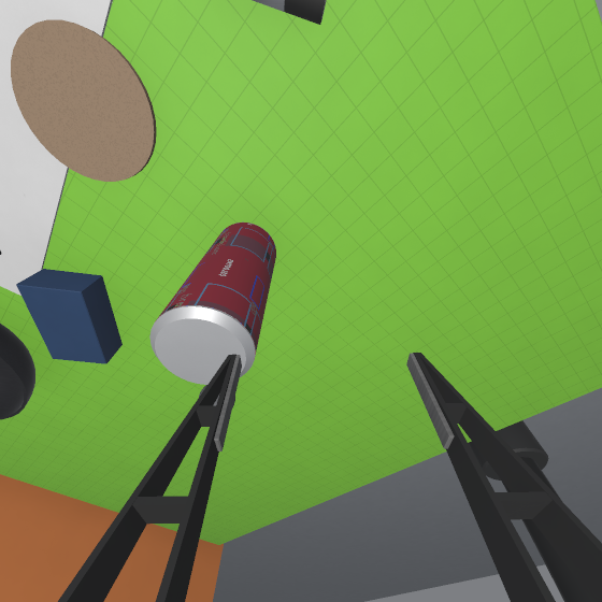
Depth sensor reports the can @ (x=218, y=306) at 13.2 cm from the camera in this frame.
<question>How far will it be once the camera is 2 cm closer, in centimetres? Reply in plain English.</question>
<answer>That would be 11.2 cm.</answer>
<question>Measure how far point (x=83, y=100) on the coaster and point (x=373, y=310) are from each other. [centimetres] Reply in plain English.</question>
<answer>Measured point to point, point (x=83, y=100) on the coaster and point (x=373, y=310) are 28.2 cm apart.</answer>
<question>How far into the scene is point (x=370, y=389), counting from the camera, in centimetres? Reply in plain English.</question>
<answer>Point (x=370, y=389) sits 35.3 cm from the camera.</answer>
